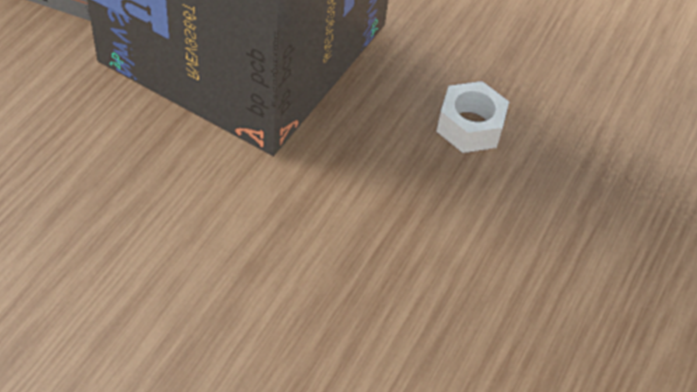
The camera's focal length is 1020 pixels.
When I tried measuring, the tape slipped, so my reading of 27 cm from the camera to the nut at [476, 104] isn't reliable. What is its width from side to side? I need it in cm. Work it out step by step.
Depth ≈ 31.6 cm
Edge pixels: (441, 109), (502, 124)
Apparent size = √((502 − 441)² + (124 − 109)²) = 63 px
Actual size = depth × apparent size / focal length = 31.6 × 63 / 1020 = 2.0 cm
